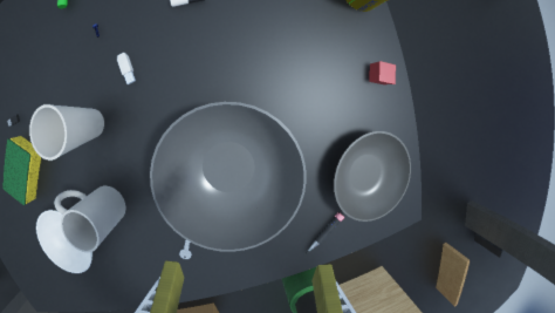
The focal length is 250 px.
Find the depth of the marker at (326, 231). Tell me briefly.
Maybe 40.3 centimetres.
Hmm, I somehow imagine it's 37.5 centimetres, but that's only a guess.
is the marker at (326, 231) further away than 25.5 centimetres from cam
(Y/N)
Y
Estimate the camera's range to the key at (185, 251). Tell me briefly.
Looks like 37.5 centimetres.
